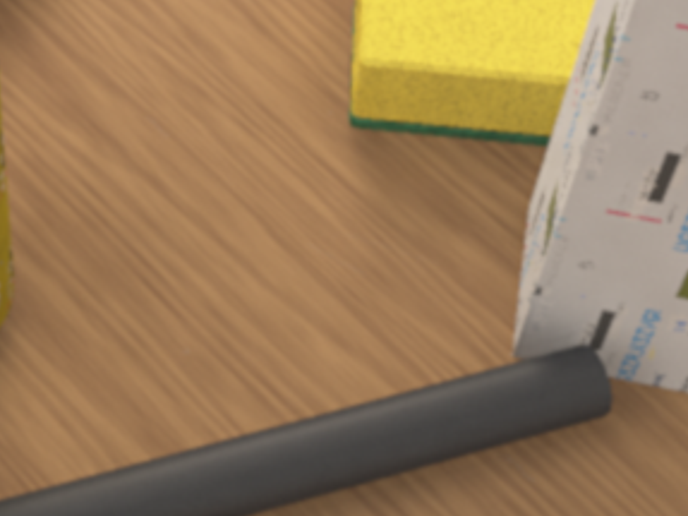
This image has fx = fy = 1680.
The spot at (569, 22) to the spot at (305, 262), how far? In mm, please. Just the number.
136
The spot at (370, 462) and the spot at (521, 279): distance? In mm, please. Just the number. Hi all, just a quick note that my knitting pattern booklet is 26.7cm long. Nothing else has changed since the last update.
106
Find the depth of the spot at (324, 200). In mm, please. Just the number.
624
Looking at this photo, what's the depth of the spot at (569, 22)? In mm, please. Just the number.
635
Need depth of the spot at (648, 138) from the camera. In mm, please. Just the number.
492
